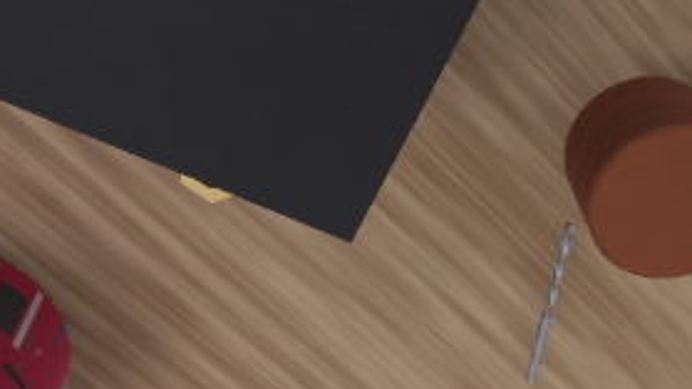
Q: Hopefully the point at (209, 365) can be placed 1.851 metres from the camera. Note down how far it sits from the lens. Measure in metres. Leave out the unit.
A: 0.358
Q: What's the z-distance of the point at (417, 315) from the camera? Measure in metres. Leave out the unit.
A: 0.349
